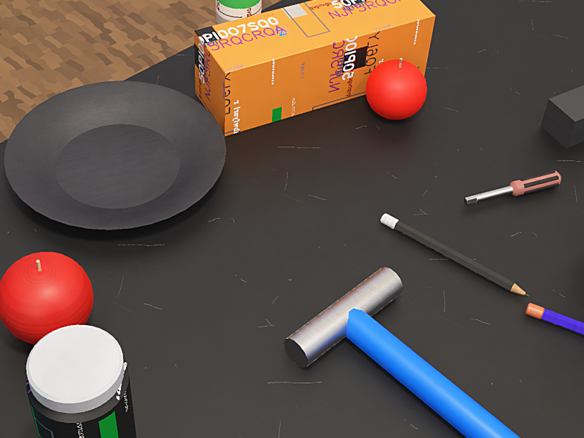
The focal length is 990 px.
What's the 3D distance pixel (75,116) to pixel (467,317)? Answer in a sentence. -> The distance from pixel (75,116) to pixel (467,317) is 416 millimeters.
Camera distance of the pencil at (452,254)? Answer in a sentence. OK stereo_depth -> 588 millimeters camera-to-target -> The pencil at (452,254) has a depth from the camera of 588 millimeters.
